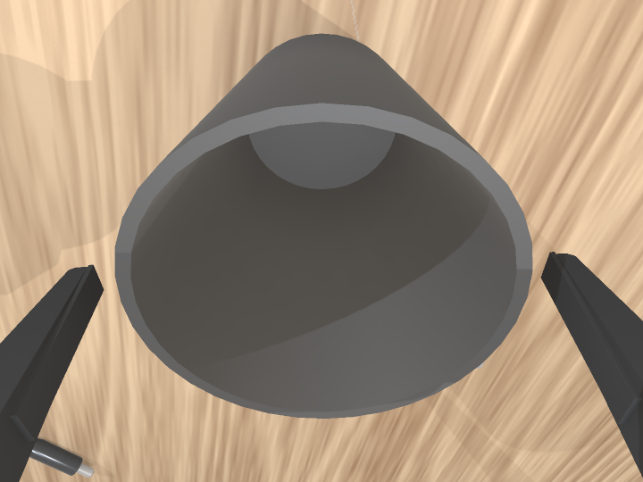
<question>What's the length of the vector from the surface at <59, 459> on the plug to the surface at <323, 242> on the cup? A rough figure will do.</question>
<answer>From the surface at <59, 459> on the plug to the surface at <323, 242> on the cup it is 23 centimeters.</answer>
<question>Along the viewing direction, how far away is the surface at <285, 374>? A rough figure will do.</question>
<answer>Seen from the camera, the surface at <285, 374> lies at a depth of 13 centimeters.</answer>
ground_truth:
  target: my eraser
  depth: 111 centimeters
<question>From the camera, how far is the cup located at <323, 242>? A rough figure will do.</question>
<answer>The camera is separated from the cup located at <323, 242> by 16 centimeters.</answer>
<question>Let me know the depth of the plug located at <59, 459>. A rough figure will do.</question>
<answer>The plug located at <59, 459> has a depth from the camera of 29 centimeters.</answer>
